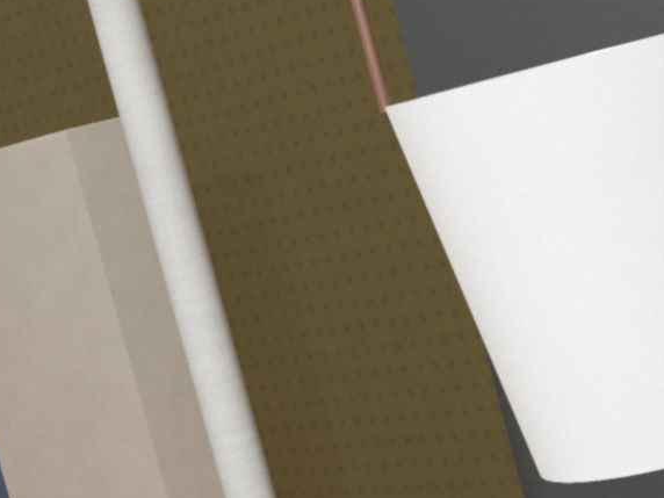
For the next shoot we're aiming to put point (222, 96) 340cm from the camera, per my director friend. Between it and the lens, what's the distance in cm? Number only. 468.9
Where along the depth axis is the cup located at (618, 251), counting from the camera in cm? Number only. 51
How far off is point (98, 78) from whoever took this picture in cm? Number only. 500.5
